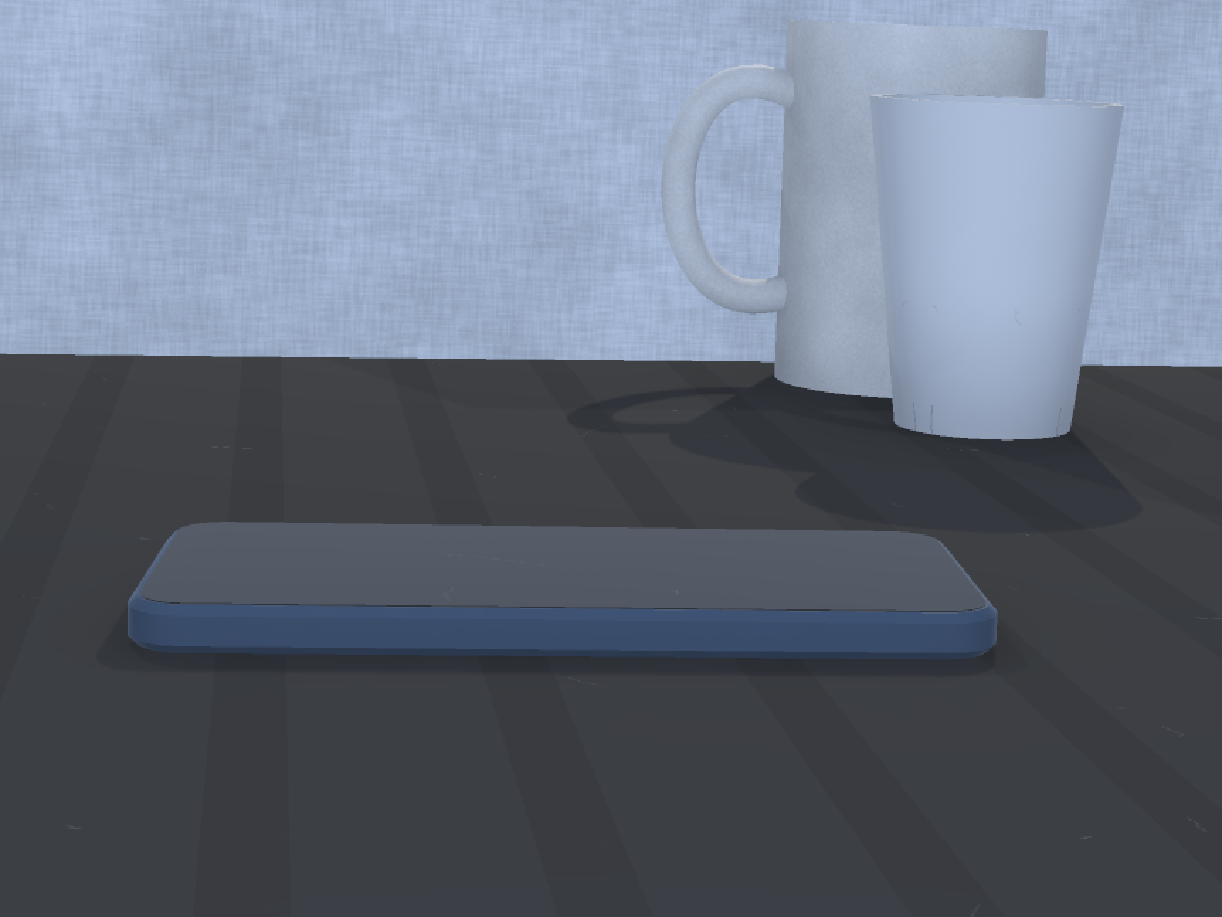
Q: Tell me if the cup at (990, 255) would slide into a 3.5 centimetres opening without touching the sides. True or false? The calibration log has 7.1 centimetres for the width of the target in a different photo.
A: False
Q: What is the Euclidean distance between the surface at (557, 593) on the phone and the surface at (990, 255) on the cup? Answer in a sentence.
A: The segment joining the surface at (557, 593) on the phone and the surface at (990, 255) on the cup has a length of 24.3 centimetres.
